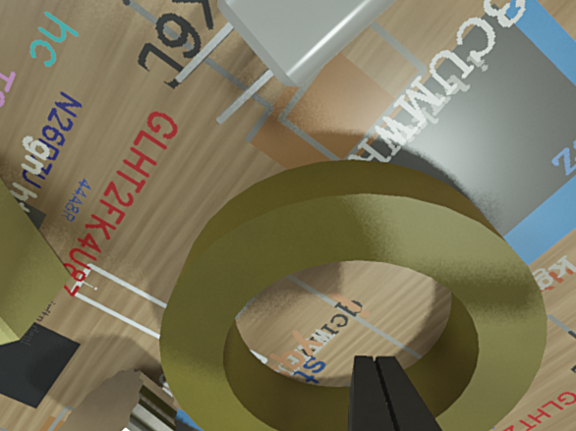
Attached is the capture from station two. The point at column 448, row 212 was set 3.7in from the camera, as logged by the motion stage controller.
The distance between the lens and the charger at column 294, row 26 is 3in.
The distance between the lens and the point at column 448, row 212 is 3.7in.
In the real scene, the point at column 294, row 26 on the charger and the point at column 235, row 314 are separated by 2.8in, point to point.
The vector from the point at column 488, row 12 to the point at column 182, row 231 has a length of 3.9in.
